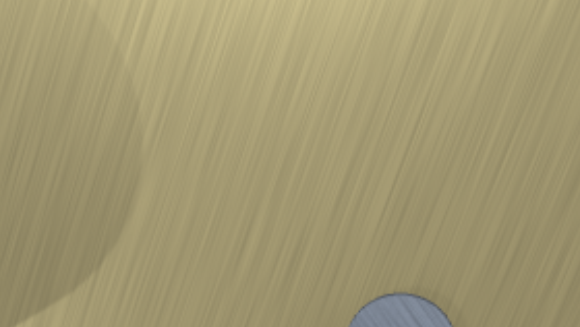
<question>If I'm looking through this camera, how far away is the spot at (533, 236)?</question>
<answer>21.9 cm.</answer>
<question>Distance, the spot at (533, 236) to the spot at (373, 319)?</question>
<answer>4.1 cm.</answer>
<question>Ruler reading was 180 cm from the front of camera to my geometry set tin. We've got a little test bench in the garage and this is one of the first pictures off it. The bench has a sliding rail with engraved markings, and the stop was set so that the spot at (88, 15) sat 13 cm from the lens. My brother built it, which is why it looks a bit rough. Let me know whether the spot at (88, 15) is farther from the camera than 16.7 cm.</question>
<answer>No.</answer>
